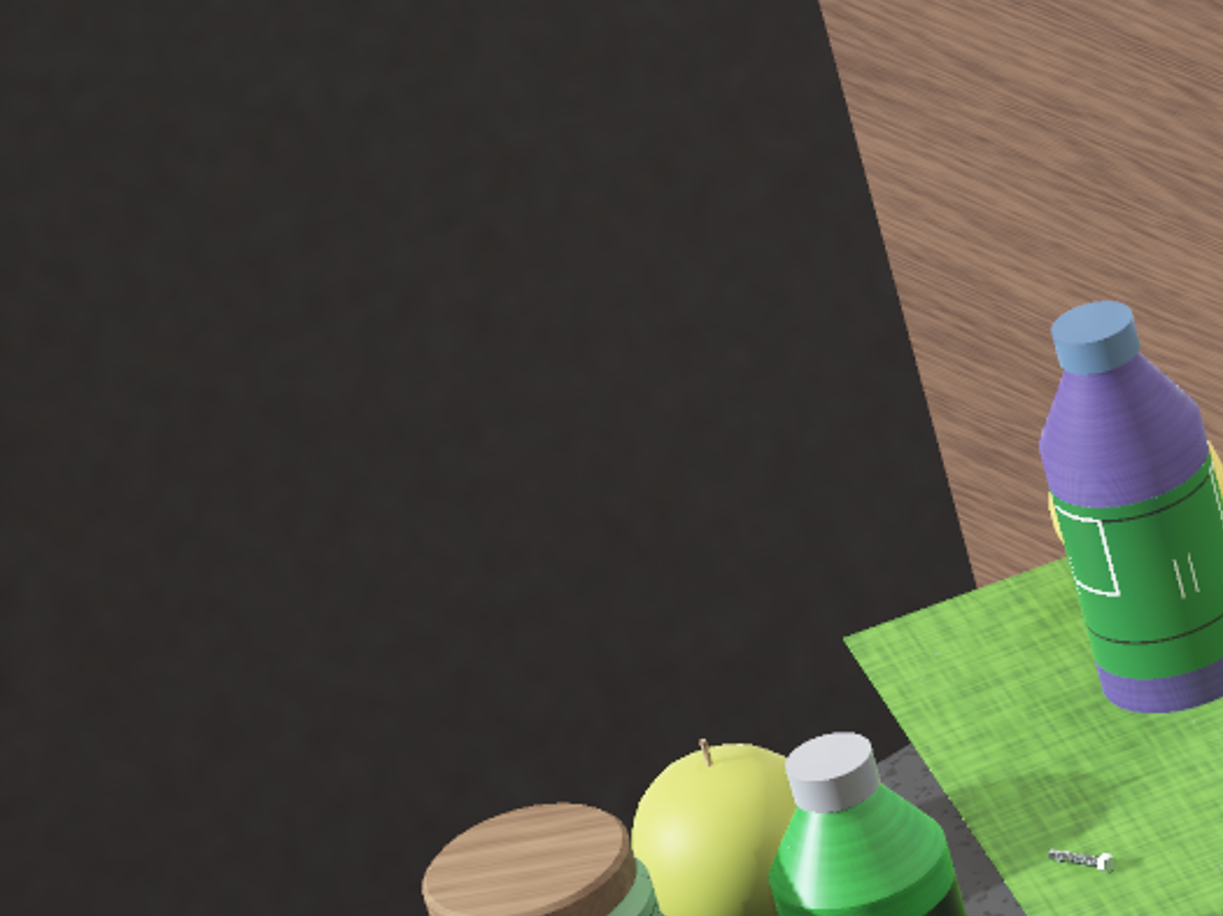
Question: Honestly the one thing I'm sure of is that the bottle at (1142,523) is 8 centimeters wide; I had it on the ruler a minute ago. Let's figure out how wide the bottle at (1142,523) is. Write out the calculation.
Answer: True size = 8.0 cm (from the question)
No estimate is needed, so the answer is 8.0 cm.
